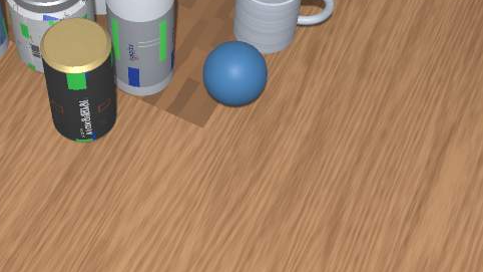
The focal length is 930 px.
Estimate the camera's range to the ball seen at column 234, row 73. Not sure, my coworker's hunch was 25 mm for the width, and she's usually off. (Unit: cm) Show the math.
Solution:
True span ≈ 6.5 cm
Edges: (202, 73), (267, 73)
Span in pixels = 267 − 202 = 65 px
Depth = focal length × true span ÷ span in pixels = 930 × 6.5 ÷ 65 = 93.0 cm
